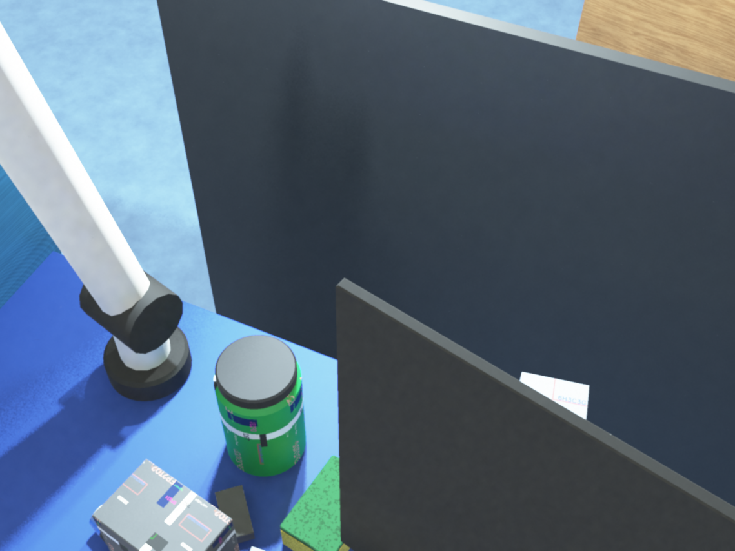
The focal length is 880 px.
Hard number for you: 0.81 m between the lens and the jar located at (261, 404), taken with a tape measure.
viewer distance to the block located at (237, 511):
0.87 m
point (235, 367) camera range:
0.83 m
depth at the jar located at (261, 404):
0.81 m
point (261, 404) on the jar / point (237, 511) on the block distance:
0.14 m
